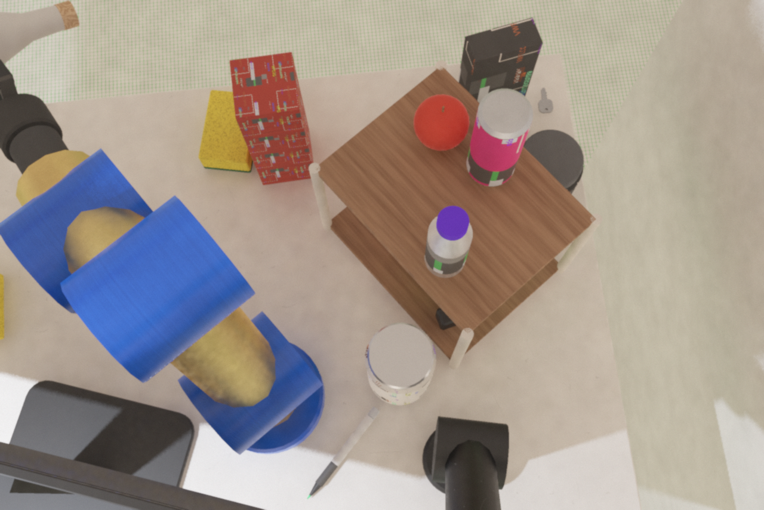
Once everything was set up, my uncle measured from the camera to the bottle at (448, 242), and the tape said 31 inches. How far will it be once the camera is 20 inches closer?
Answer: 11 inches
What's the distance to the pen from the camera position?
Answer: 40.4 inches
